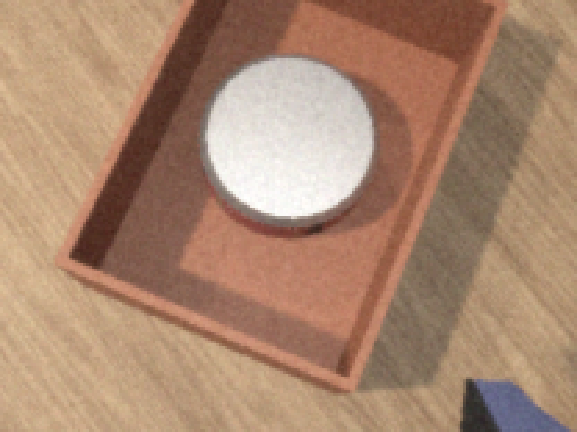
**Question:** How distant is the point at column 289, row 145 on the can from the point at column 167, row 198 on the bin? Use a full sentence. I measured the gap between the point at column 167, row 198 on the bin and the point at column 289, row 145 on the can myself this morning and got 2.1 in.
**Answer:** In the real scene, the point at column 167, row 198 on the bin and the point at column 289, row 145 on the can are separated by 2.1 in, point to point.

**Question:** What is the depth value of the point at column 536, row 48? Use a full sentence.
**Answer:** Relative to the camera, the point at column 536, row 48 sits at a depth of 13.1 in.

